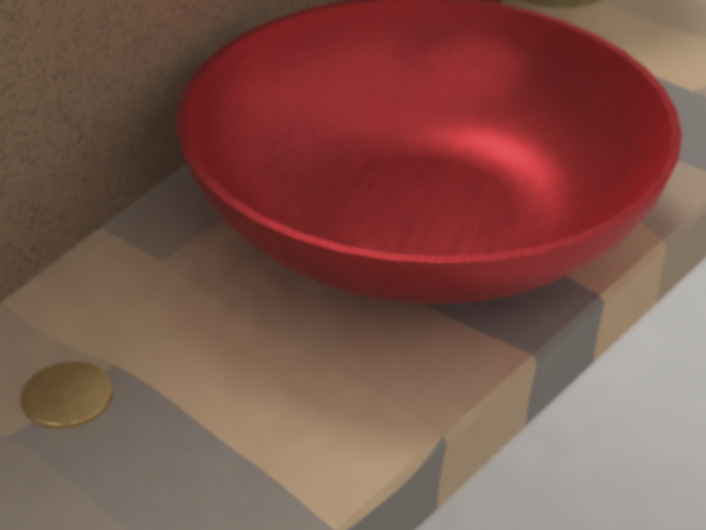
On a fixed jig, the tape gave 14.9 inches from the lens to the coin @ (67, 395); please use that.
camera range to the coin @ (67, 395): 14.9 inches.
